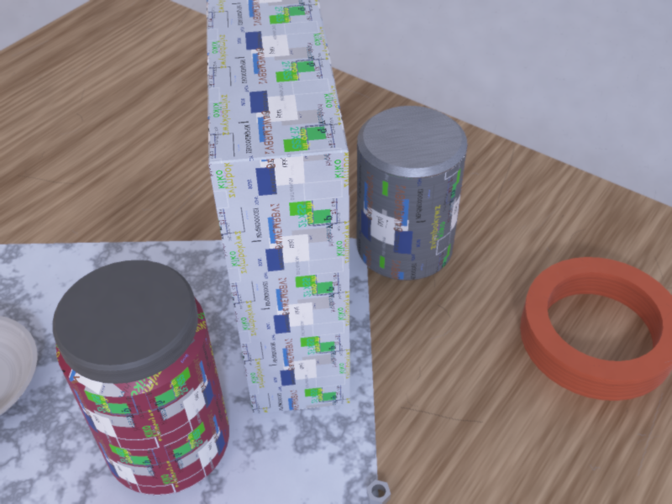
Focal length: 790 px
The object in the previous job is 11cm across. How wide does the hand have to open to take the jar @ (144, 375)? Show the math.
Depth ≈ 41.5 cm
Endpoints: (80, 407), (211, 346)
Apparent size = sqrt((211 - 80)^2 + (407 - 346)^2) = 145 px
Physical size = depth * apparent size / focal length = 41.5 * 145 / 790 = 7.6 cm
